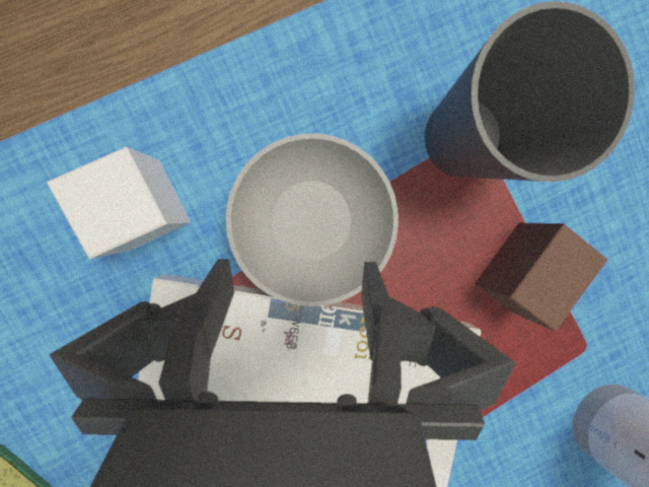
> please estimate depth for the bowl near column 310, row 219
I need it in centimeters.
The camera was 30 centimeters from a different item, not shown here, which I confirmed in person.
23.9 centimeters
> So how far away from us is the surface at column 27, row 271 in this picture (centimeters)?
22.9 centimeters
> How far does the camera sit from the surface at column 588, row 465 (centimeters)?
28.2 centimeters
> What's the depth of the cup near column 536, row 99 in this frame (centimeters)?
21 centimeters
